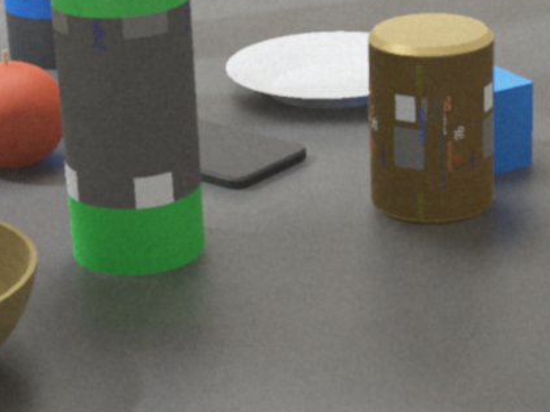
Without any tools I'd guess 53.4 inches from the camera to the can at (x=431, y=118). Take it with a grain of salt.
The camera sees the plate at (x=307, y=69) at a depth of 53.7 inches.
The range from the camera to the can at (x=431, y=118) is 42 inches.
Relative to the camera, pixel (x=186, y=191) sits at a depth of 41.2 inches.
